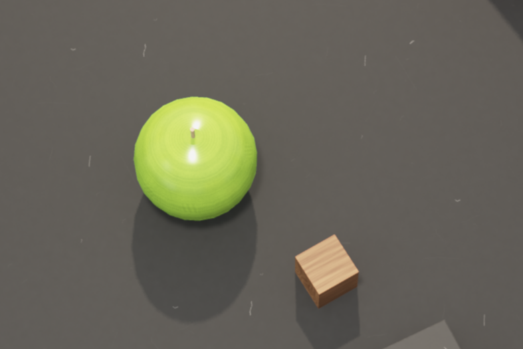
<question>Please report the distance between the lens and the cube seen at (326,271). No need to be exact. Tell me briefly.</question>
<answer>The cube seen at (326,271) is at a depth of 113 cm.</answer>
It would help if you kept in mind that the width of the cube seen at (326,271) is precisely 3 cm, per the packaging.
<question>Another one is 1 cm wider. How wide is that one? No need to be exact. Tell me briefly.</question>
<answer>That would be 4 cm.</answer>
